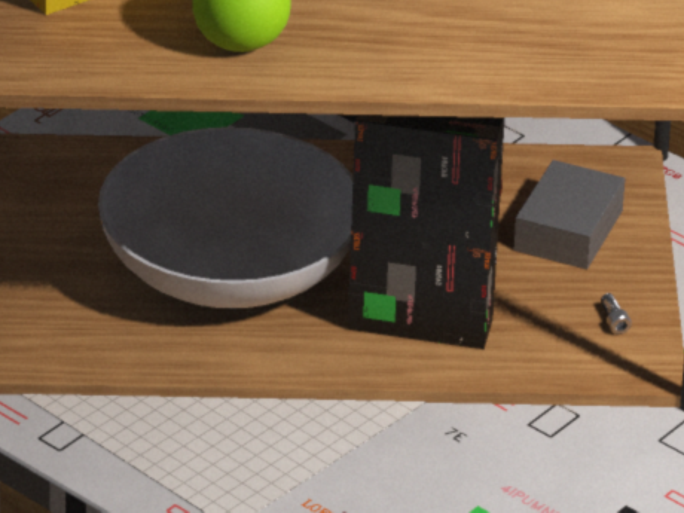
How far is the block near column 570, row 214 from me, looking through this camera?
about 315 centimeters
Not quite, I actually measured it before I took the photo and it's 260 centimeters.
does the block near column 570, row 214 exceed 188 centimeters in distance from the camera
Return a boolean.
true
